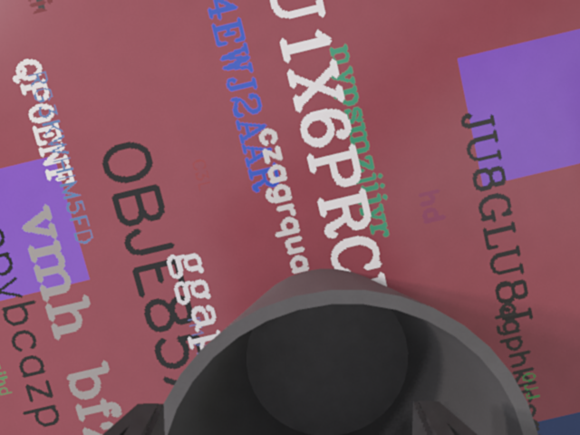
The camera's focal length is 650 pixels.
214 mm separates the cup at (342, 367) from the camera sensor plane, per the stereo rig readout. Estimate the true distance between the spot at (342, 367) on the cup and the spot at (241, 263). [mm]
48 mm

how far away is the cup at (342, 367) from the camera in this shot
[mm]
214 mm

